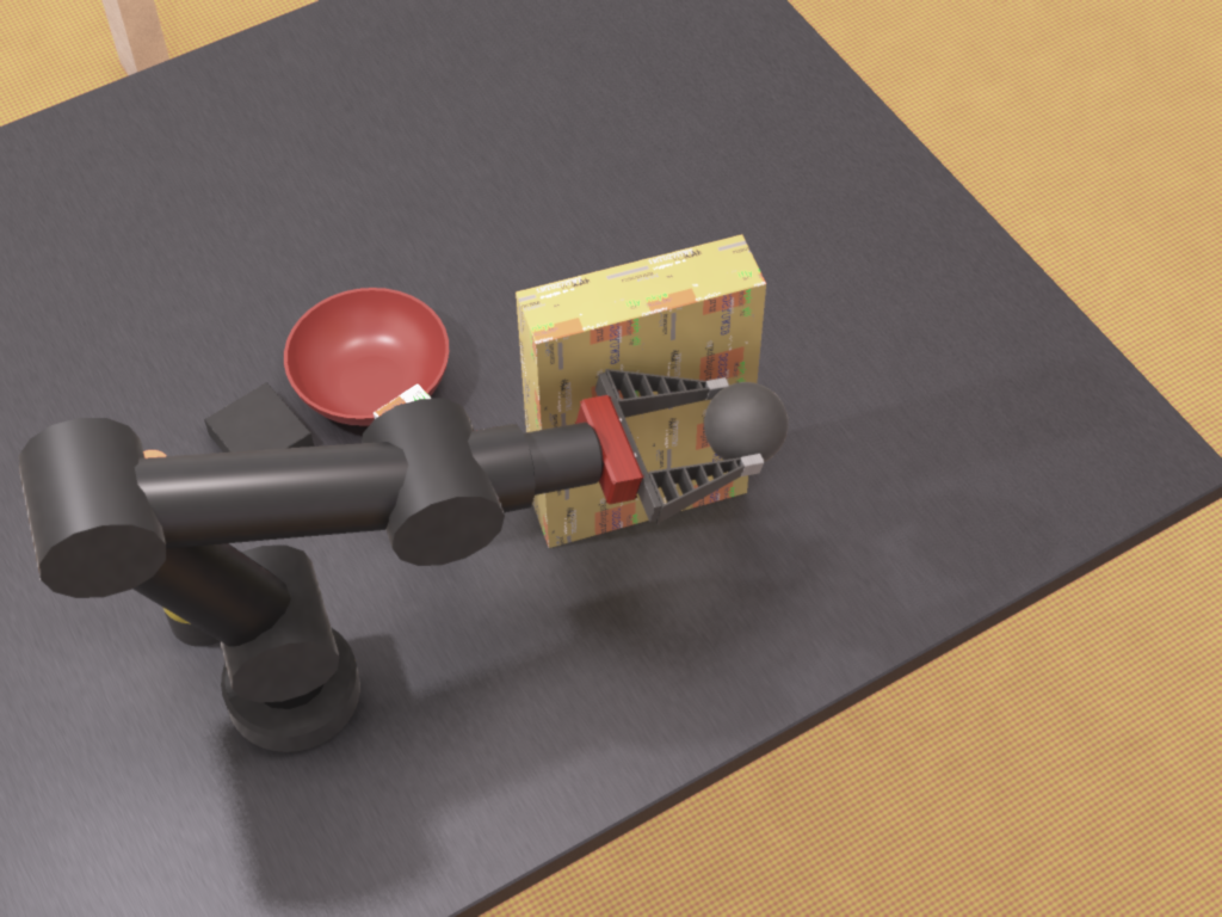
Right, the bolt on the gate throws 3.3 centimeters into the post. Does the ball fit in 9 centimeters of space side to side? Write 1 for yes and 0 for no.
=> 1
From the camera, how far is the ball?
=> 148 centimeters
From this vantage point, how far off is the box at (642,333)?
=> 149 centimeters
